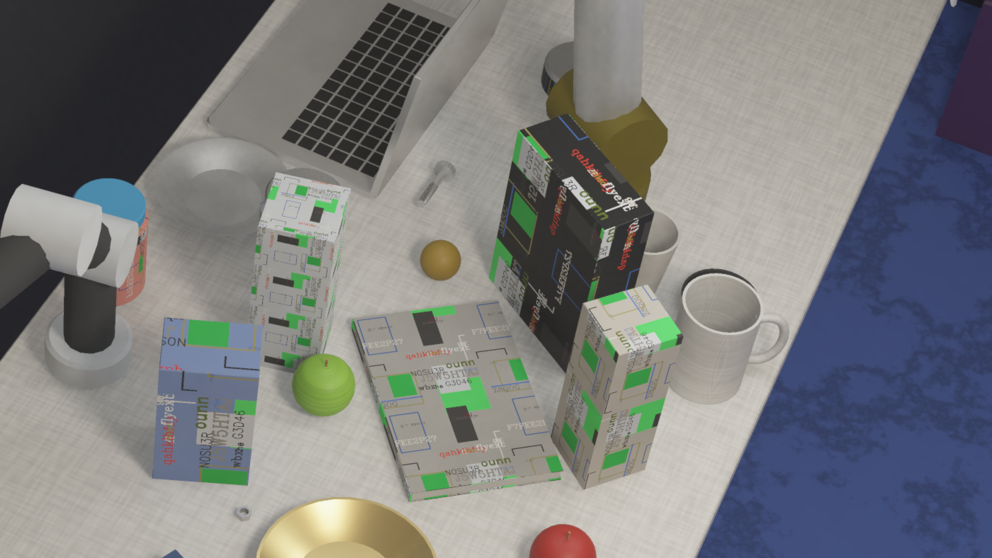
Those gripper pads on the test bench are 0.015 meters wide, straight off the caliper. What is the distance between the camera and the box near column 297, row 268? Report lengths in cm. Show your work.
Physical span: about 8.4 cm
Opposite edges: (254, 268), (338, 280)
Apparent span = sqrt((338 - 254)^2 + (280 - 268)^2) = 85 px
Focal length: about 2530 px
Depth = focal length * physical span / apparent span = 2530 * 8.4 / 85 = 250.0 cm
